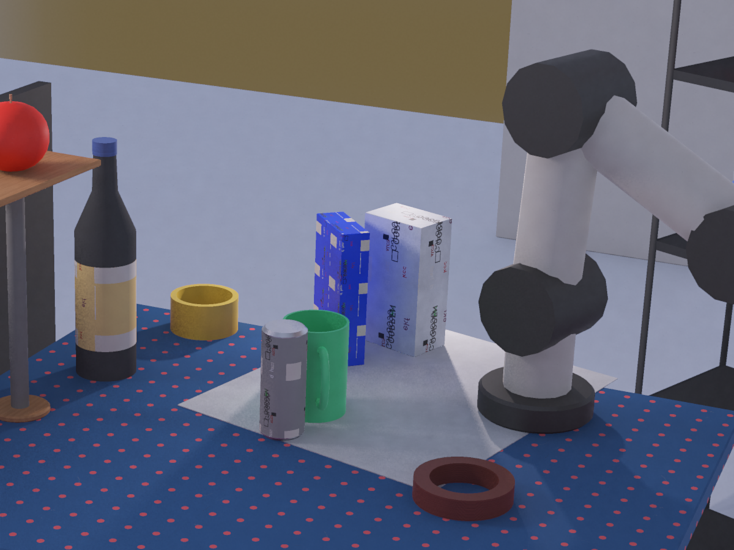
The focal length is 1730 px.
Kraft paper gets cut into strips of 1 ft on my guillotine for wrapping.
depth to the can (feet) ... 6.5
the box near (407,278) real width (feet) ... 0.3
